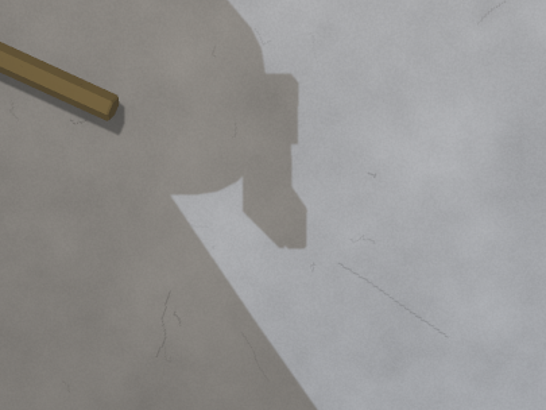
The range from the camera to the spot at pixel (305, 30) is 204 mm.
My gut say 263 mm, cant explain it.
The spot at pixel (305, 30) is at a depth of 204 mm.
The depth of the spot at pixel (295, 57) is 206 mm.
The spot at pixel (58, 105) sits 212 mm from the camera.
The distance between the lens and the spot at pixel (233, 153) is 211 mm.
